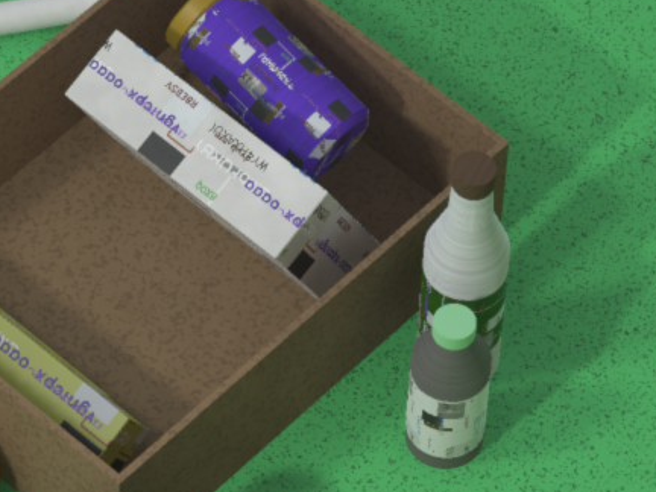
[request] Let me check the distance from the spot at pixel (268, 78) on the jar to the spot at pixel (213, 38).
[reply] 0.05 m
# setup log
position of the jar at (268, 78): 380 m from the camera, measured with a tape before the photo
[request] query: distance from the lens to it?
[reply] I think there's been a mix-up: it looks like 3.72 m, not 380 m.
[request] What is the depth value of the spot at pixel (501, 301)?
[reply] 3.68 m
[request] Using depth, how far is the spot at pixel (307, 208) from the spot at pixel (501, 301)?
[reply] 0.16 m
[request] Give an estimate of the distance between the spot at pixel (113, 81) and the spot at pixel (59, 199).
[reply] 0.16 m
